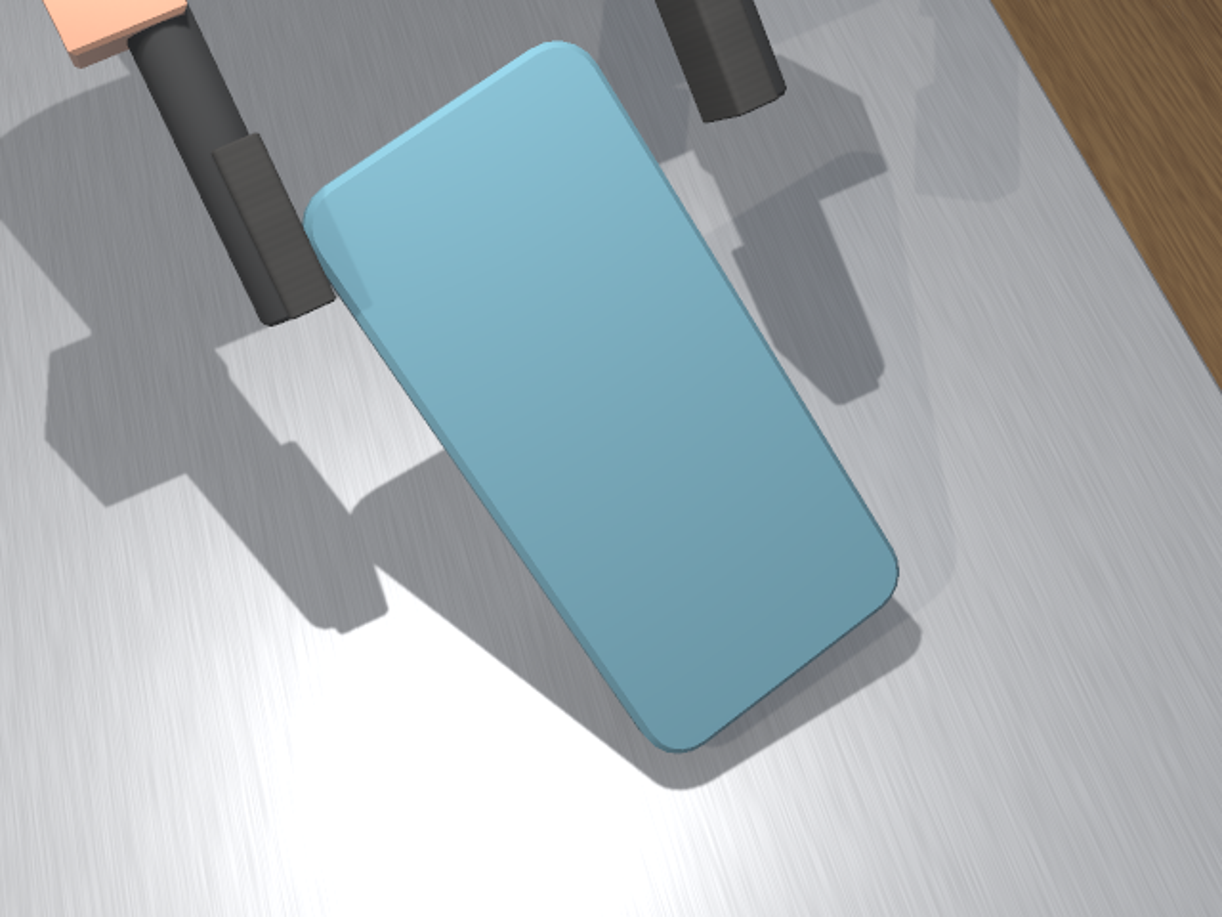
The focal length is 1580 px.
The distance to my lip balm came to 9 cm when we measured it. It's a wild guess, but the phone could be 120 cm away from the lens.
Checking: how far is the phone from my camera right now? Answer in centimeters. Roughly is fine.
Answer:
34 cm
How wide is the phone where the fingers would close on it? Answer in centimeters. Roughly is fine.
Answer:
7 cm
